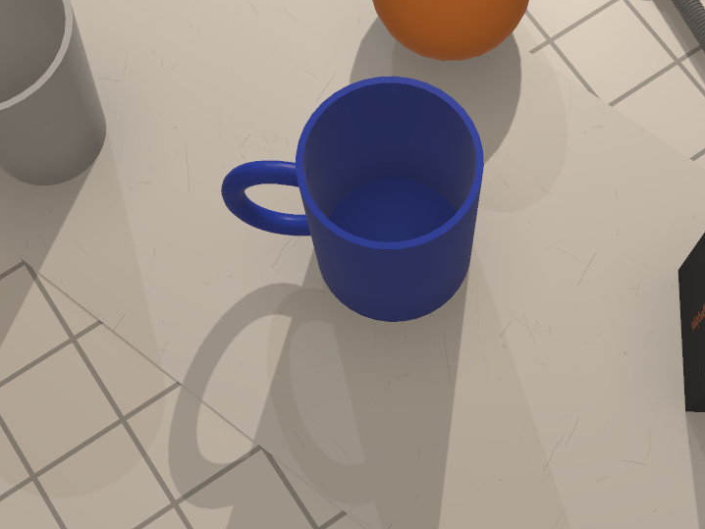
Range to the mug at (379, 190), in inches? About 21.9 inches
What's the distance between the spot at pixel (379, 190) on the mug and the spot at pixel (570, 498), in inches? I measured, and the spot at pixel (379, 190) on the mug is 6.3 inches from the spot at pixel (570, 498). 6.3 inches
